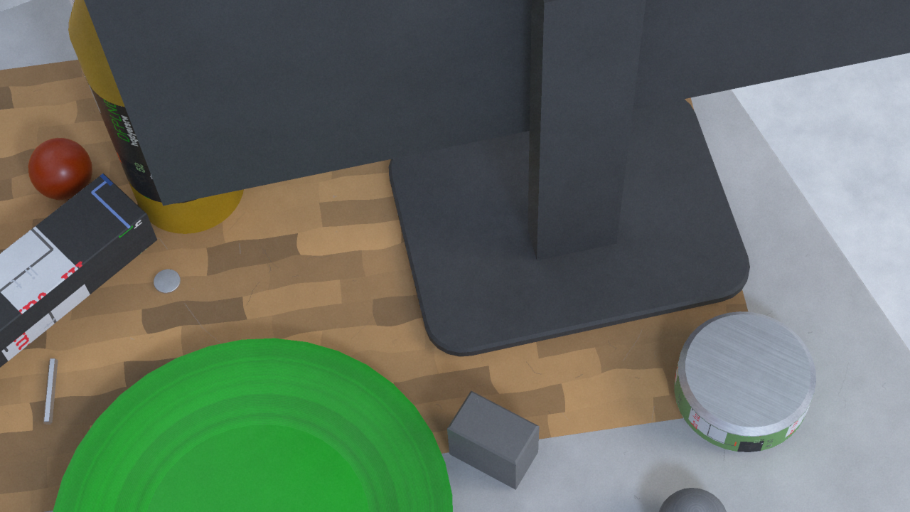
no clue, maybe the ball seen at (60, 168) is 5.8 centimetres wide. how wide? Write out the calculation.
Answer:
Distance: about 103.6 cm
Edge pixels: (35, 187), (84, 149)
Apparent size = sqrt((84 - 35)^2 + (187 - 149)^2) = 62 px
Focal length: about 1520 px
Real size = distance * apparent size / focal length = 103.6 * 62 / 1520 = 4.2 cm
